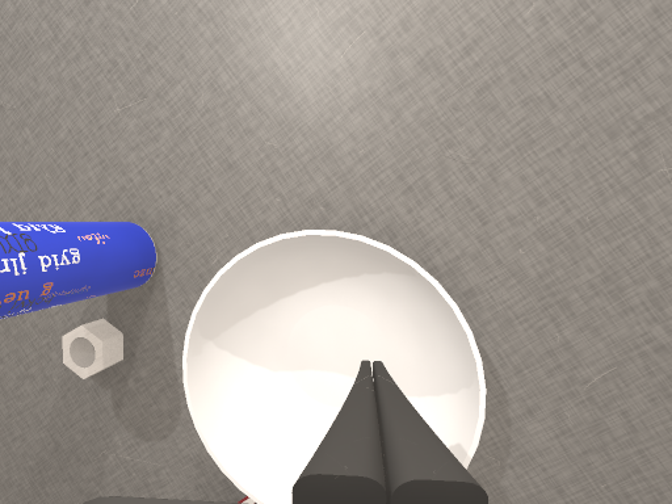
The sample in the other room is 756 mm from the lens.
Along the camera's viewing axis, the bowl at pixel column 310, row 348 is 256 mm out.
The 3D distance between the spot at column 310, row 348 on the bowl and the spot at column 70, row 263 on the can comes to 158 mm.
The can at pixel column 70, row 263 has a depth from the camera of 208 mm.
